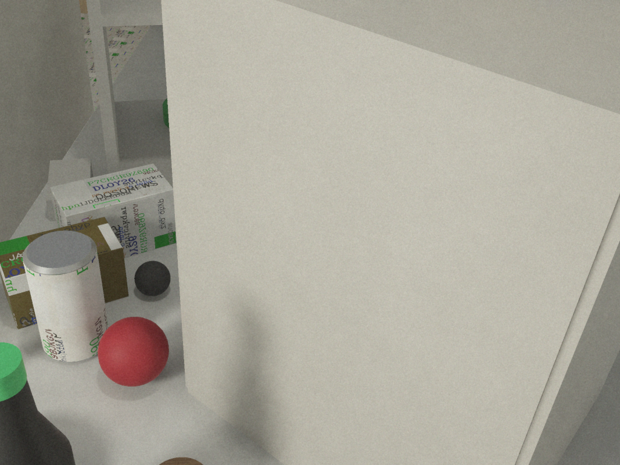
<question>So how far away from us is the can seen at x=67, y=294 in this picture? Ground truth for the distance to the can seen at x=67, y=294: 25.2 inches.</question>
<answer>25.2 inches</answer>
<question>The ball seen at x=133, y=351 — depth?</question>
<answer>25 inches</answer>
